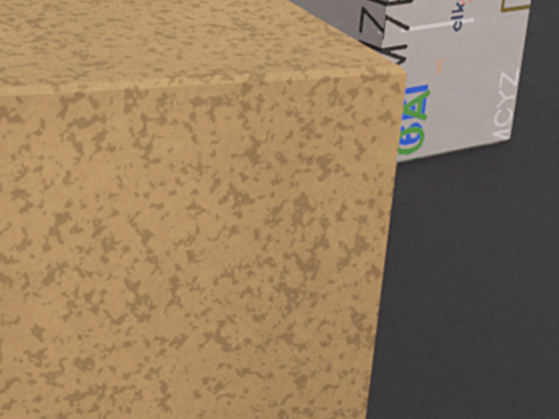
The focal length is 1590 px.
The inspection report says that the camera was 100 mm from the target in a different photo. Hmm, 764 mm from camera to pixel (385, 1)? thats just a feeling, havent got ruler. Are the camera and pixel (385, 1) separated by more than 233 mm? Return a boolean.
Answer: true
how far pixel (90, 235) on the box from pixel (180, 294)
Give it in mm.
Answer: Taking depth into account, pixel (90, 235) on the box and pixel (180, 294) are 15 mm apart.
